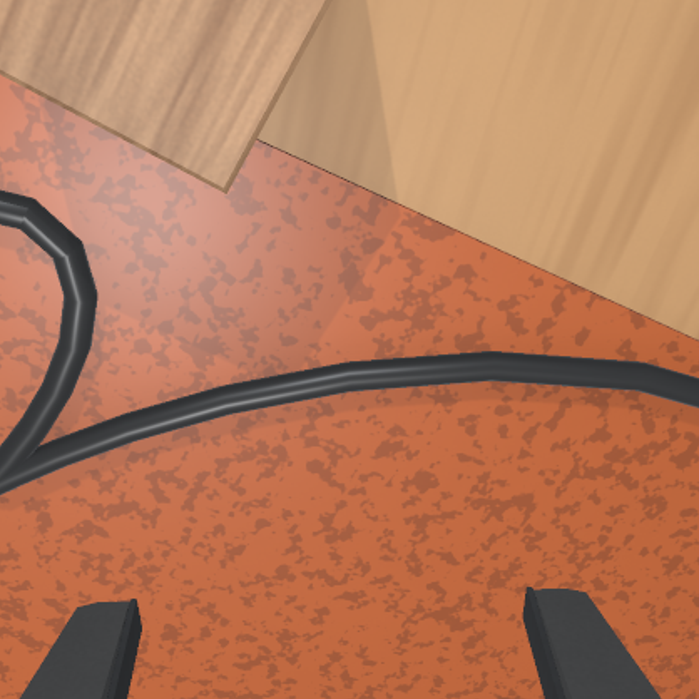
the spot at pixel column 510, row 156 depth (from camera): 17.2 cm
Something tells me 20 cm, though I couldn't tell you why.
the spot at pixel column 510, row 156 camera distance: 17.2 cm
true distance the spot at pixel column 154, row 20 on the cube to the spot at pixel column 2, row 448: 11 cm
